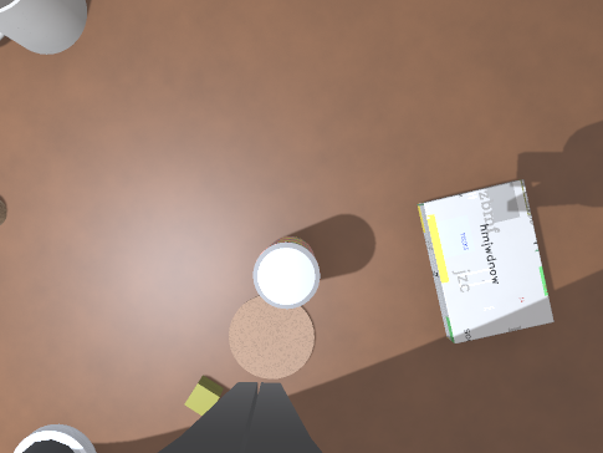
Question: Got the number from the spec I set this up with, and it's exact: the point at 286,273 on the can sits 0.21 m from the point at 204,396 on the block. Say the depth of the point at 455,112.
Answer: About 0.546 m

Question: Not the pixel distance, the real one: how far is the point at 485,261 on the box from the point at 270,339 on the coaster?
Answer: About 0.247 m

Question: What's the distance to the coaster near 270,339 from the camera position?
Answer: About 0.545 m

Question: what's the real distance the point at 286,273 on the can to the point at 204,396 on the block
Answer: 0.21 m

